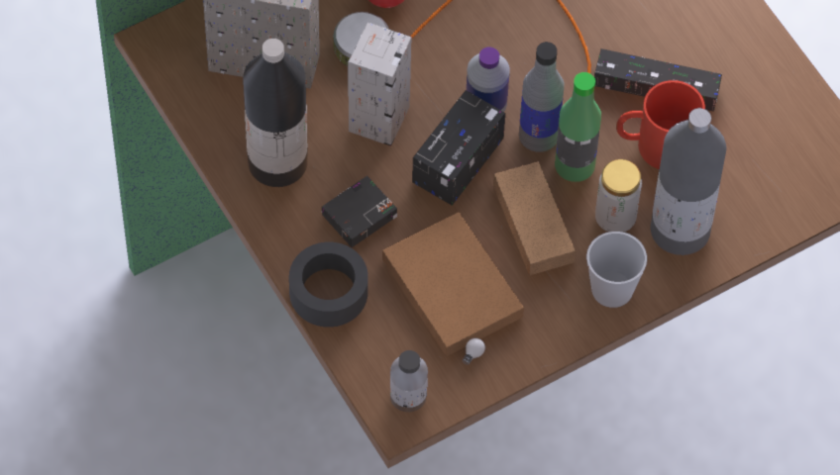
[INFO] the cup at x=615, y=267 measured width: 0.08 m
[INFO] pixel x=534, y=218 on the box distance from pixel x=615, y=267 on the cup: 0.14 m
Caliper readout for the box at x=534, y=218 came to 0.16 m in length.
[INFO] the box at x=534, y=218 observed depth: 4.64 m
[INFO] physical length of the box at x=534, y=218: 0.16 m
